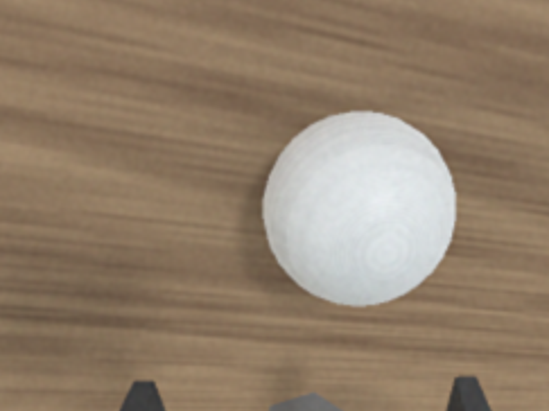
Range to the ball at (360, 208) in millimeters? 131 mm
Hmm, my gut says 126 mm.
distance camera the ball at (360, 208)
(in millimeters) 131 mm
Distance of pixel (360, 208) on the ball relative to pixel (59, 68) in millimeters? 102 mm
